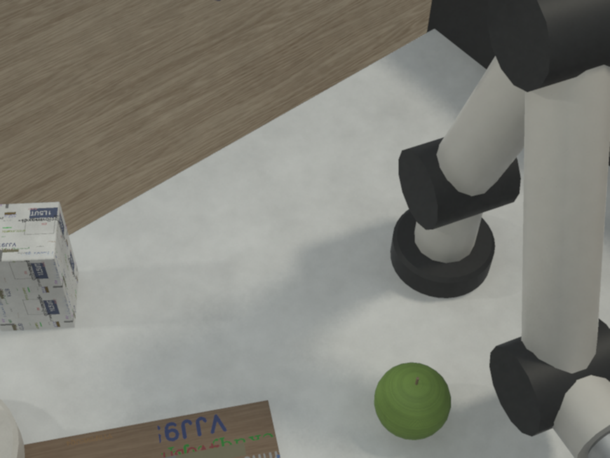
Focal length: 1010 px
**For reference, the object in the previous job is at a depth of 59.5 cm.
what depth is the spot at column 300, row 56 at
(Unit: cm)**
257.8 cm.

